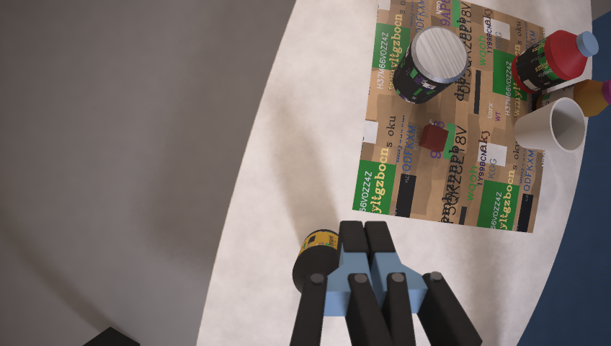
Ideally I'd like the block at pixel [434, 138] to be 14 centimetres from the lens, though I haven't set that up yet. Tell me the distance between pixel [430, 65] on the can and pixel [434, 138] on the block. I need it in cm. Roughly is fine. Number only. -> 12
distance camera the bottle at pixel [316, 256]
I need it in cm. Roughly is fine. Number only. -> 31
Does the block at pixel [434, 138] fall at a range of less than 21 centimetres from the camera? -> No
